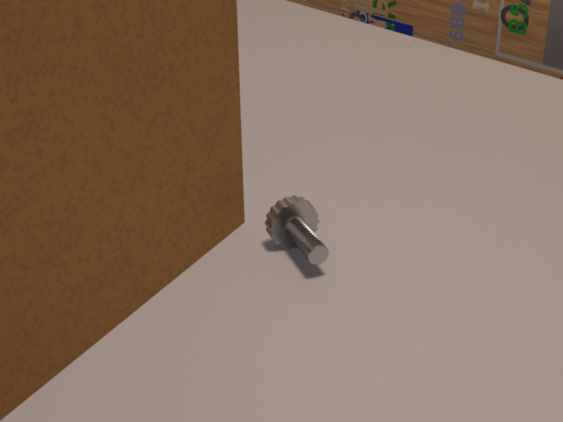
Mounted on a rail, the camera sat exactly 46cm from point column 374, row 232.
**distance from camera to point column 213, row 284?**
42.5cm

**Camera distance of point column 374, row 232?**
46cm

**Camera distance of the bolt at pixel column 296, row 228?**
43.4cm

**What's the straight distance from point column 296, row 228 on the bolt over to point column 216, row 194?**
3.9cm

